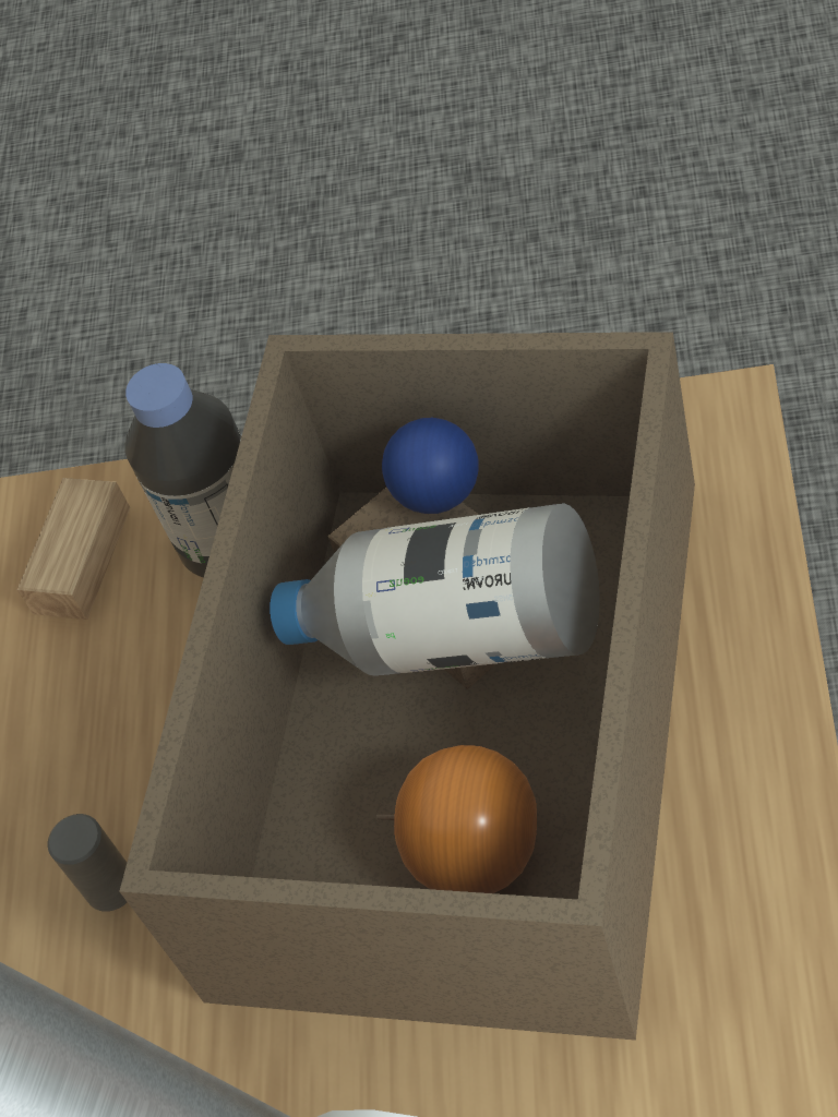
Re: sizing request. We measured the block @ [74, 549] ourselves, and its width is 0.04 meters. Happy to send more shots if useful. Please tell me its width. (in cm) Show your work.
Physical size = 4.0 cm (from the question)
No estimate is needed, so the answer is 4.0 cm.
